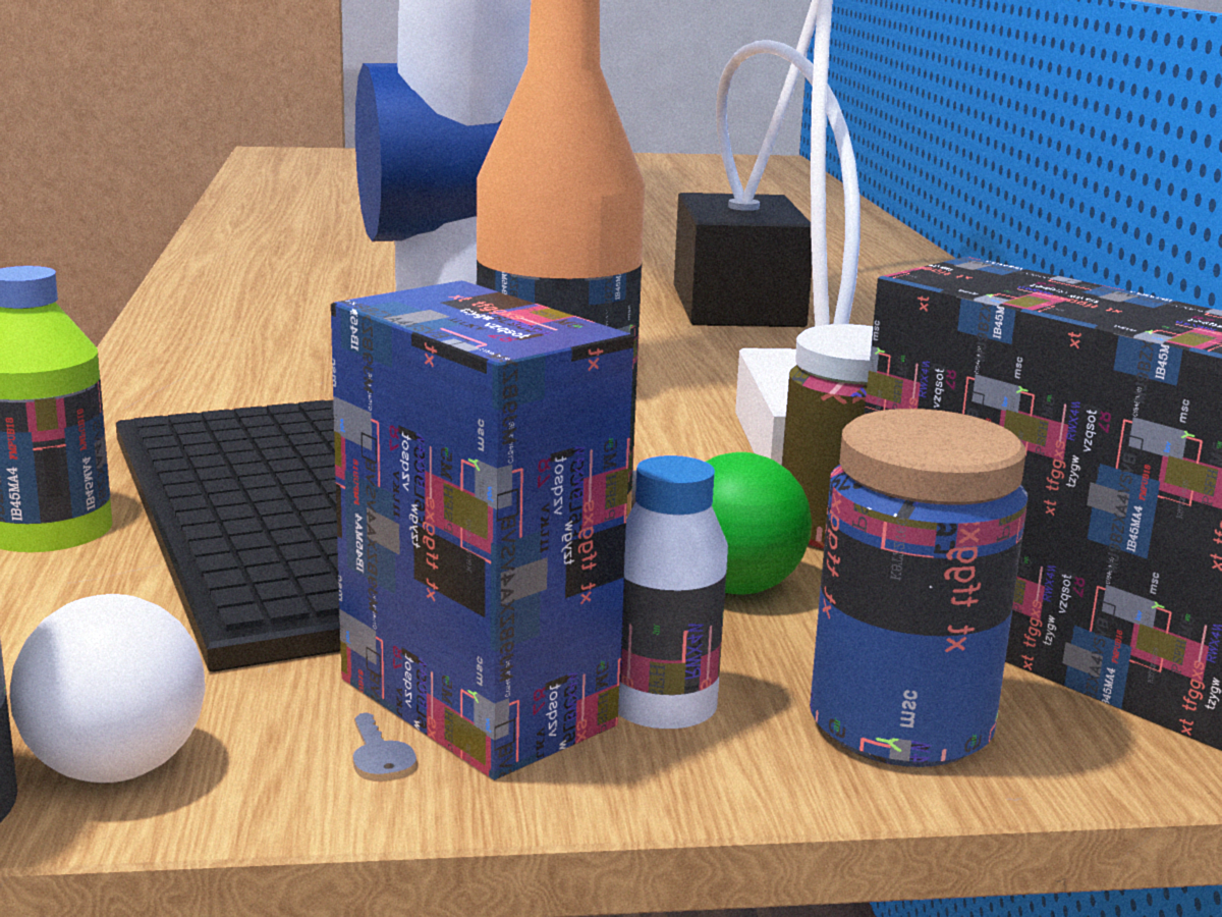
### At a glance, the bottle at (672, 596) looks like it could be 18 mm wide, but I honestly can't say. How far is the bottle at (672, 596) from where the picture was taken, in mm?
around 577 mm

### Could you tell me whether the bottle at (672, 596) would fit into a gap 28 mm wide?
no

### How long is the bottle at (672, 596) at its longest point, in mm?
around 107 mm

